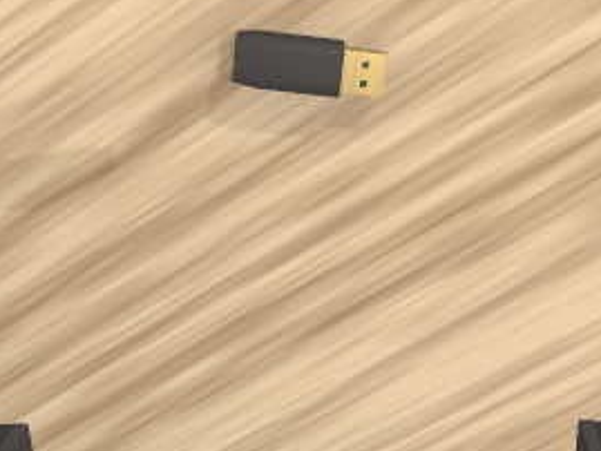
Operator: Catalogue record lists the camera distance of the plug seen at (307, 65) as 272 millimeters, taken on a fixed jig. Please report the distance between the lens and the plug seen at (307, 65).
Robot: 272 millimeters
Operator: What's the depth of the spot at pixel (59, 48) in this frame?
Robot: 284 millimeters
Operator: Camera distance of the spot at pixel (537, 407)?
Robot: 327 millimeters
